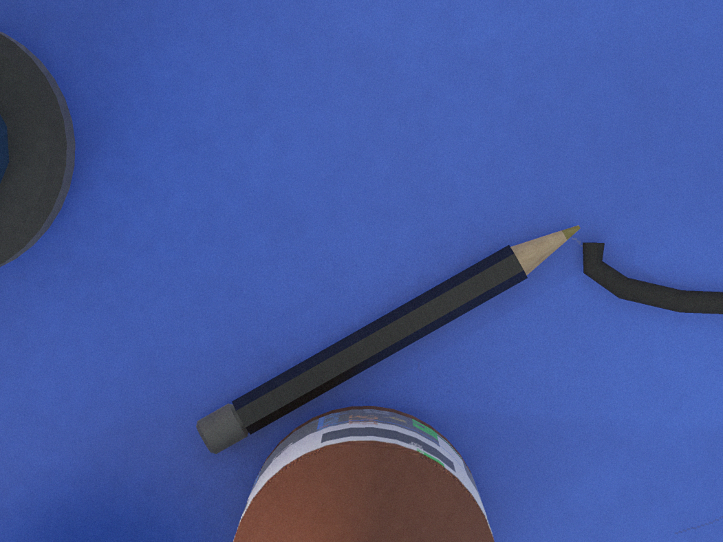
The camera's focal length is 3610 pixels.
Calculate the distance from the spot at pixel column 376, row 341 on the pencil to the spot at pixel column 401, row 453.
5.3 inches

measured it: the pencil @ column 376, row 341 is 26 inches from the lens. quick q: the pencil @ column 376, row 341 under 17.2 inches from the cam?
no

